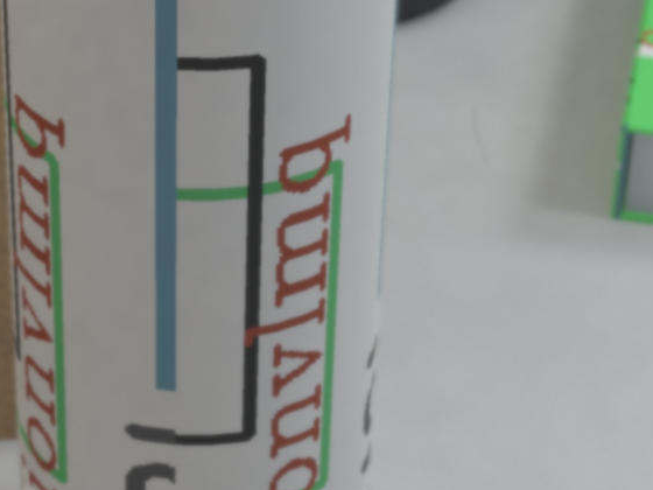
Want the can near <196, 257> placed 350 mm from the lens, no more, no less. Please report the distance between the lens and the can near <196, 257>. 347 mm
